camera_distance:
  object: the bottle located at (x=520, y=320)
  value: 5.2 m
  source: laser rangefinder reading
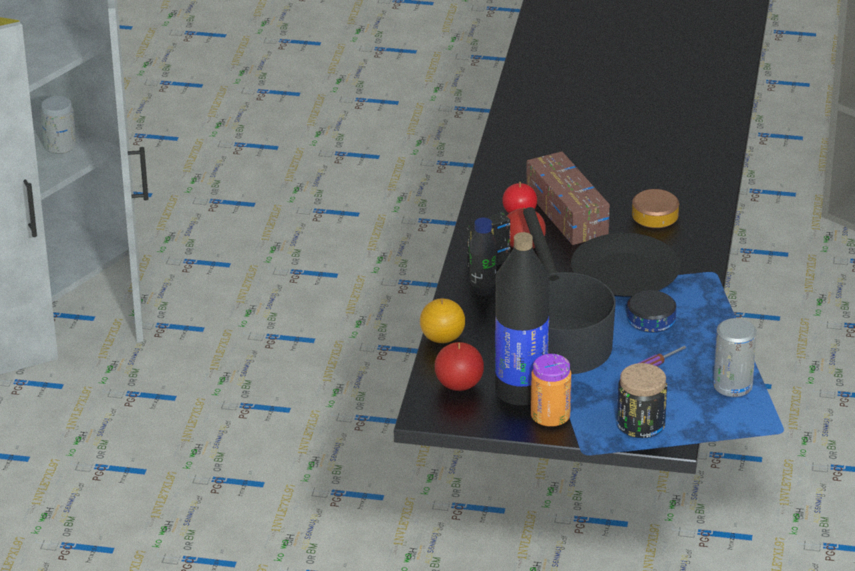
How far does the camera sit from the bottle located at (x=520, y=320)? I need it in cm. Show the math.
Depth ~ 520.0 cm, as given
So the depth is 520.0 cm.
